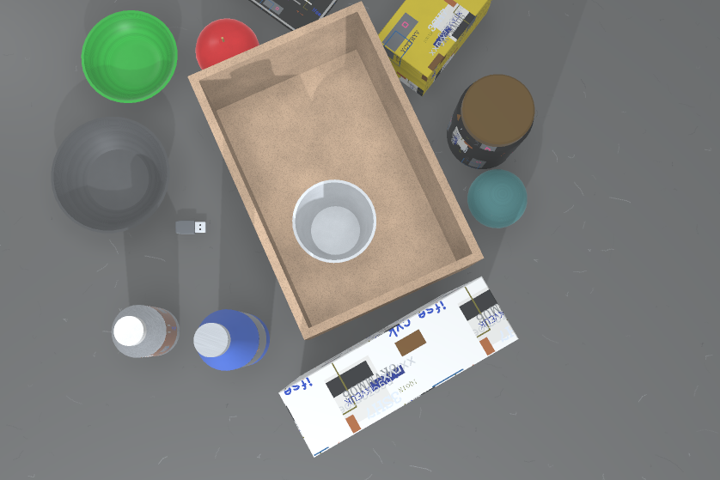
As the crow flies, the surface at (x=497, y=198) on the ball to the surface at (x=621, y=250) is 17.6 cm.
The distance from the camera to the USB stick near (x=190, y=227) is 96.5 cm.
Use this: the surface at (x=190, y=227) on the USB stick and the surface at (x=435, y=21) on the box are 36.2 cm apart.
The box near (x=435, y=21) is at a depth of 93.2 cm.
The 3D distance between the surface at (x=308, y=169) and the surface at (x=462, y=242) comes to 21.4 cm.
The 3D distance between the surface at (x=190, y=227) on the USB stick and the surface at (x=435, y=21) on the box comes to 36.2 cm.
